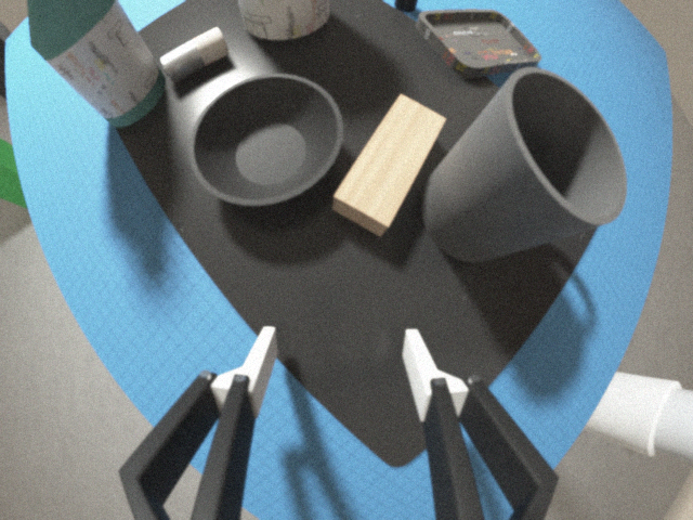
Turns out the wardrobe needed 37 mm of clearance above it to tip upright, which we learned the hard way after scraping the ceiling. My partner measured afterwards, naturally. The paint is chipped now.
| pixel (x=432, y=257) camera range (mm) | 174 |
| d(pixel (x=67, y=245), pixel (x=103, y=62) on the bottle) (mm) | 139 |
